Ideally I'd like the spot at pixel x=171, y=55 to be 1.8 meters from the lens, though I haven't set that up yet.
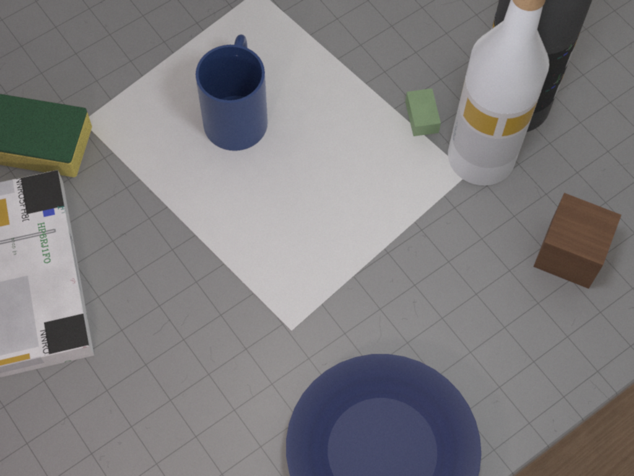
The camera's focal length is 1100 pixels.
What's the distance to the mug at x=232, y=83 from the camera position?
1.235 meters
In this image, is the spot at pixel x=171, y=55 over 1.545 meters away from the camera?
No
